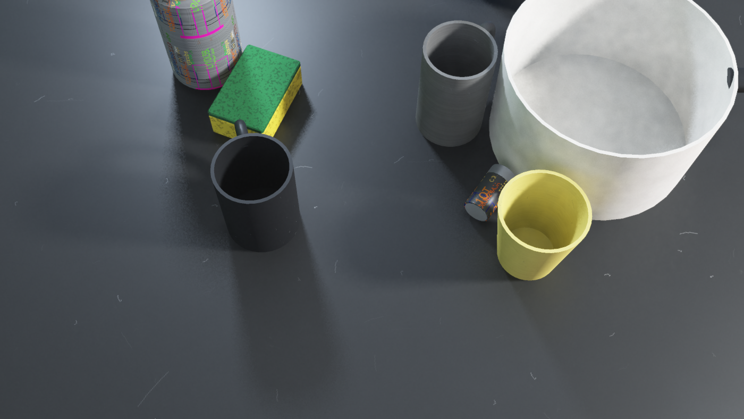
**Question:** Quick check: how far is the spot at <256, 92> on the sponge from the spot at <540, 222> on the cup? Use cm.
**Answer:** 29.2 centimetres.

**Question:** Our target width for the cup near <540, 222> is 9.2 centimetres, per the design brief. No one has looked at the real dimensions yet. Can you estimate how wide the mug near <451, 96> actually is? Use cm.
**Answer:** 6.3 centimetres.

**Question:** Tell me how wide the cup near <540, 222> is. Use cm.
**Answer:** 9.5 centimetres.

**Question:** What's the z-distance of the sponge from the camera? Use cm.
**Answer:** 78.4 centimetres.

